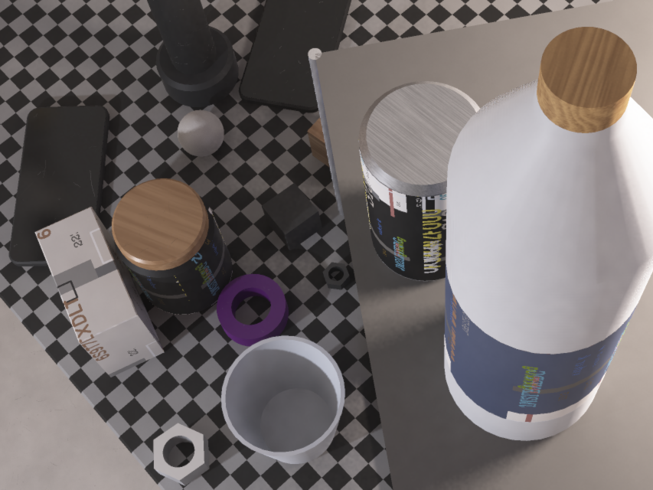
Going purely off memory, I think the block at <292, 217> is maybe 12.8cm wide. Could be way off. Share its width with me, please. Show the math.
Distance from the camera ≈ 91.5 cm
Opposite edges: (273, 230), (311, 202)
Size in pixels = √((311 - 273)² + (230 - 202)²) = 47 px
Focal length ≈ 1120 px
True size = distance from the camera × size in pixels / focal length = 91.5 × 47 / 1120 = 3.8 cm
